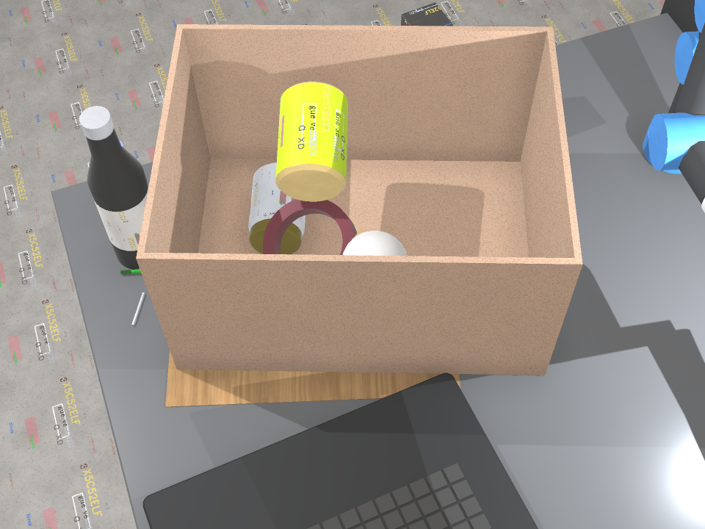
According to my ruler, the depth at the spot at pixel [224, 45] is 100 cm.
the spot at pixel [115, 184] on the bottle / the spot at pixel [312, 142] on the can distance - 20 cm
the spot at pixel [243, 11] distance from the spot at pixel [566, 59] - 130.7 cm
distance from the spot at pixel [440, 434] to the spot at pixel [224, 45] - 45.5 cm
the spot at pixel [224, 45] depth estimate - 100 cm
